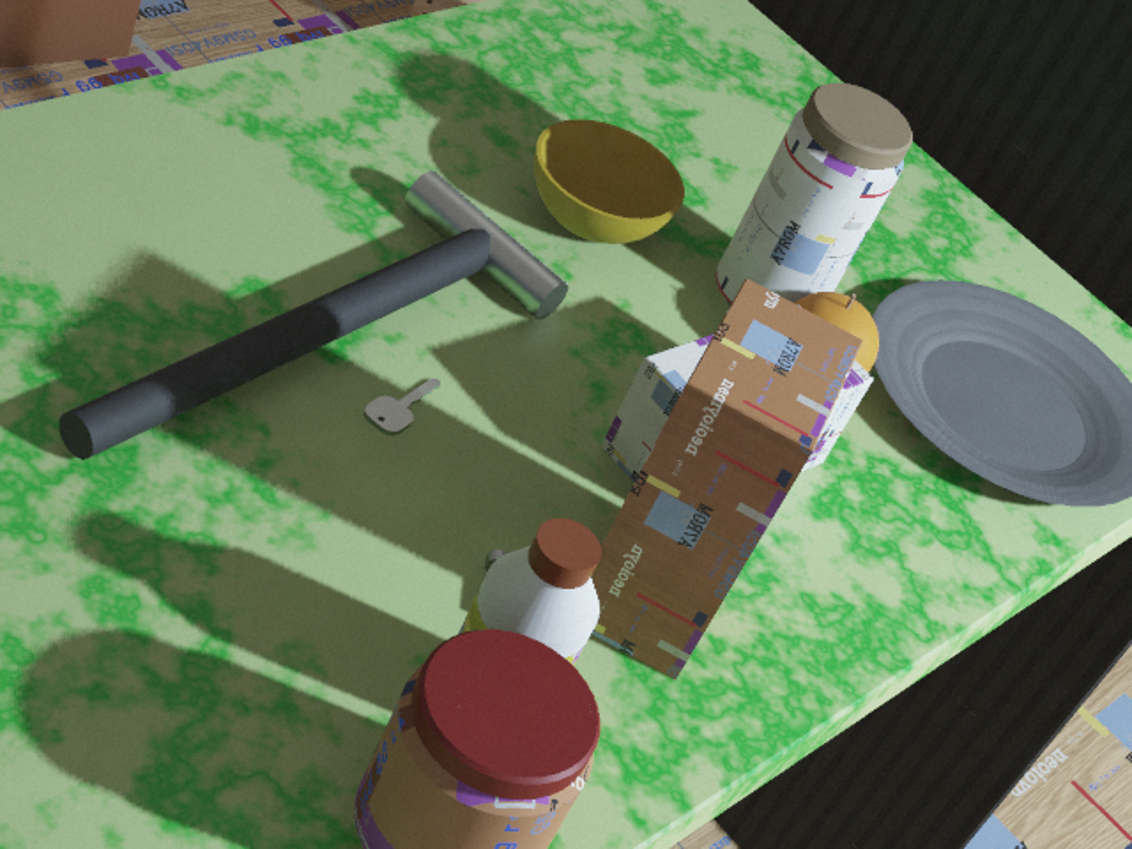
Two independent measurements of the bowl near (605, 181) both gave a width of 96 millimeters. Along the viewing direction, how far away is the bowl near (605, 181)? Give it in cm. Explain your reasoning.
True size ~ 9.6 cm (as stated)
Edge pixels: (536, 150), (671, 217)
Apparent size = sqrt((671 - 536)**2 + (217 - 150)**2) = 151 px
Focal length ~ 2040 px
Distance = focal length * true size / apparent size = 2040 * 9.6 / 151 = 129.7 cm
